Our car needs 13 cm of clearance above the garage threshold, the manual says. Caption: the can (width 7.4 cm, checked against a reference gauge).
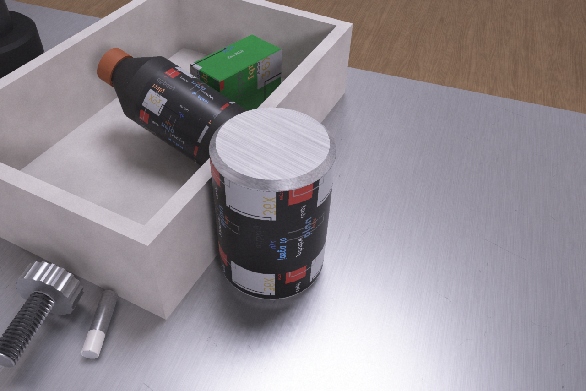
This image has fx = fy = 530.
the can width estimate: 7.4 cm
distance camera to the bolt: 34.3 cm
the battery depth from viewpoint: 34.9 cm
